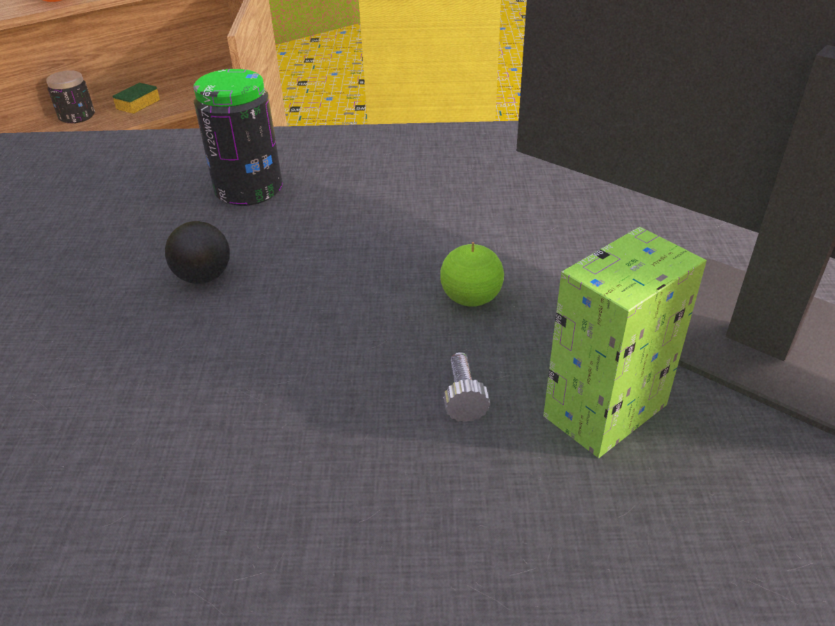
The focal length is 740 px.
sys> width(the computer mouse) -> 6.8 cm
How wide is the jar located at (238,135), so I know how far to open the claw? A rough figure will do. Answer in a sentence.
The width of the jar located at (238,135) is 8 cm.
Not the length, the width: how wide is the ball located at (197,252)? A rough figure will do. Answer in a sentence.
Width-wise, the ball located at (197,252) comes in at 6 cm.
